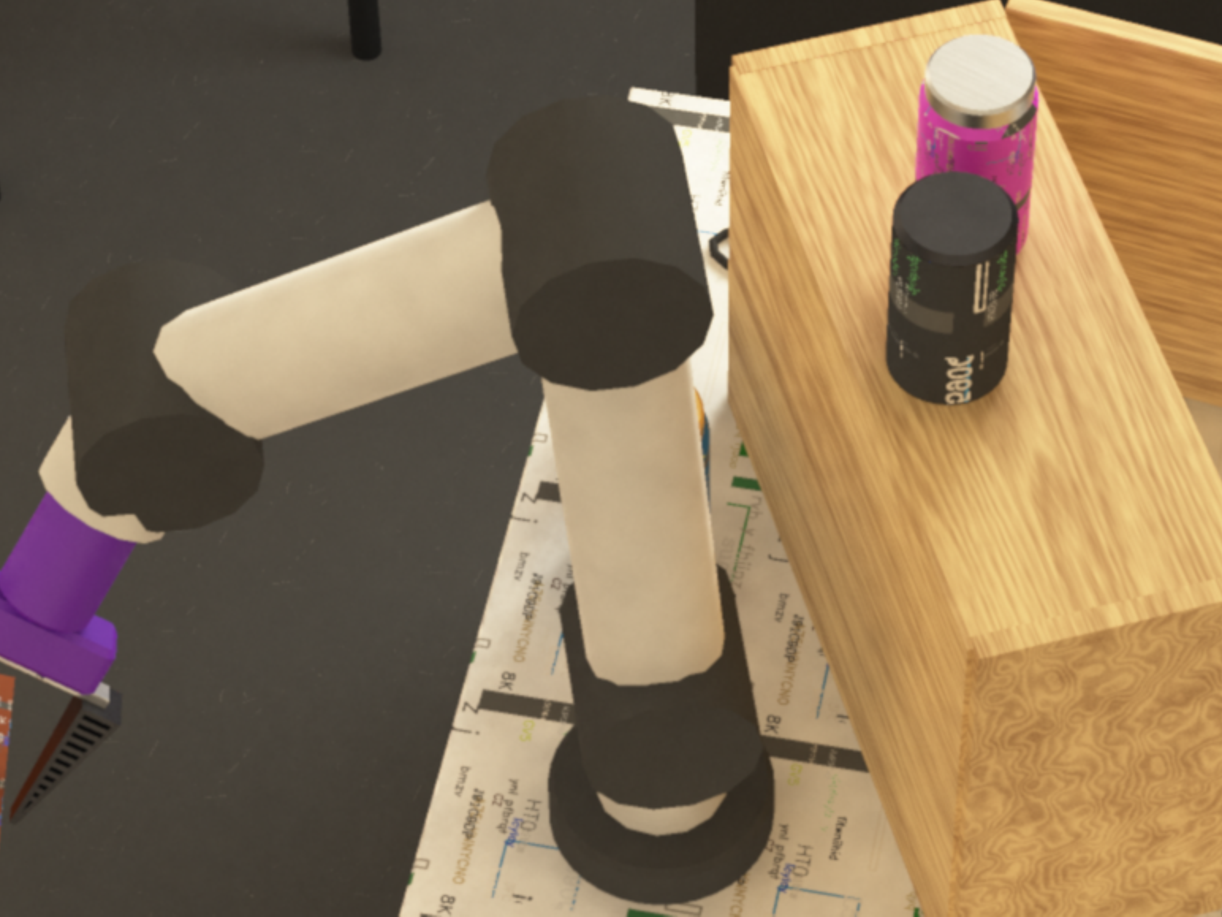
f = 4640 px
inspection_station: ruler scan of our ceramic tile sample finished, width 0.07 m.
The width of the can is 0.06 m.
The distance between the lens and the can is 2.41 m.
